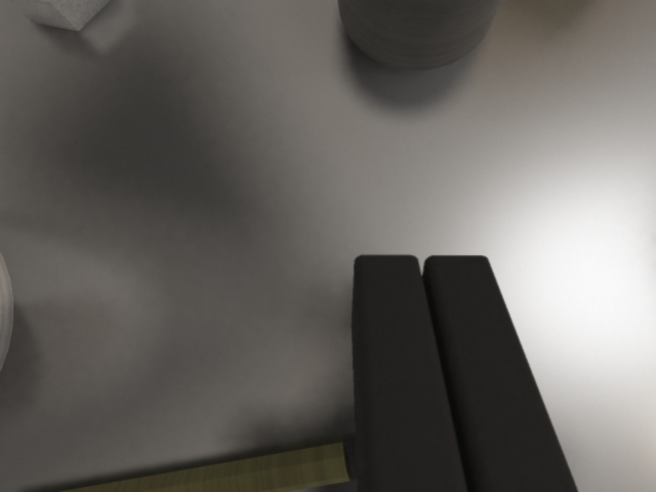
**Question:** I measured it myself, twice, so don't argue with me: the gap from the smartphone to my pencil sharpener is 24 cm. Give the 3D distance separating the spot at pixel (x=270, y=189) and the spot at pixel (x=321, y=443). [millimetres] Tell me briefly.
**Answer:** 67 mm

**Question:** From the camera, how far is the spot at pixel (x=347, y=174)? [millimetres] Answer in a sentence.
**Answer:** The spot at pixel (x=347, y=174) sits about 130 mm away.

